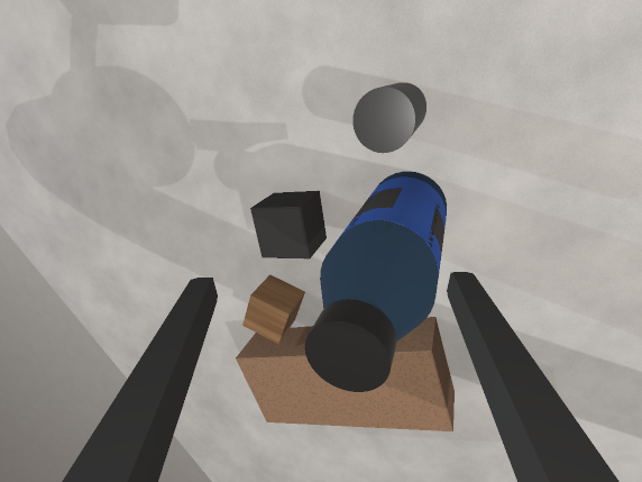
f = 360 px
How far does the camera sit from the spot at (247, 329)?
14 inches
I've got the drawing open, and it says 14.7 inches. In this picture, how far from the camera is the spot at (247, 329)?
14.7 inches
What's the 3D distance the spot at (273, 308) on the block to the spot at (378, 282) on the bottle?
6.8 inches
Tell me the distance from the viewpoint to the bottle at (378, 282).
5.6 inches
